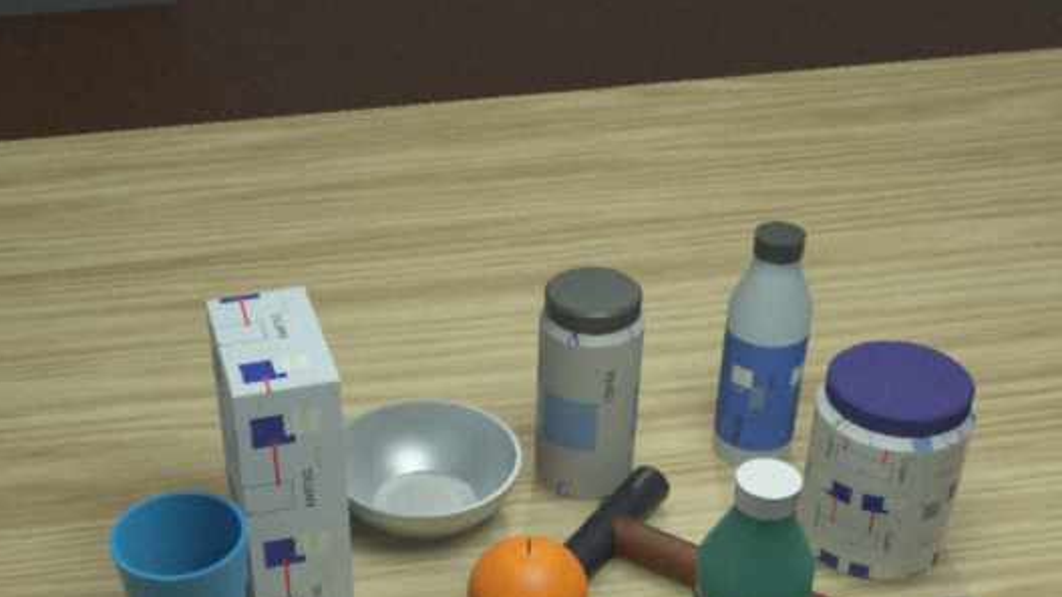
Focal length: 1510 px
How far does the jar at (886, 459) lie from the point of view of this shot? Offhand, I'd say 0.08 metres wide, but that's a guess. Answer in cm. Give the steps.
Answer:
Real size ≈ 8.4 cm
Edge pixels: (809, 445), (961, 475)
Size in the image = √((961 - 809)² + (475 - 445)²) = 155 px
Distance = focal length · real size / size in the image = 1510 · 8.4 / 155 = 81.8 cm
